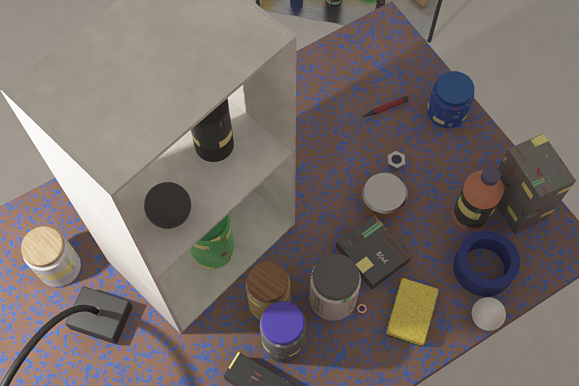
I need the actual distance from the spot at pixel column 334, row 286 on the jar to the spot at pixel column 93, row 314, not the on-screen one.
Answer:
41.6cm
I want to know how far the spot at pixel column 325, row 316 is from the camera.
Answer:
134.8cm
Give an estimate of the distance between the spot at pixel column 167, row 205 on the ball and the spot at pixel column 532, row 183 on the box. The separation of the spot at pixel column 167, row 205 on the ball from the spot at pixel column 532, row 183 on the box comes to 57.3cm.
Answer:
57.3cm
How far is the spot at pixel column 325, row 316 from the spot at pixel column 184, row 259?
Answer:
25.7cm
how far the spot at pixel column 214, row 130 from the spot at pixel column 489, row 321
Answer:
54.5cm
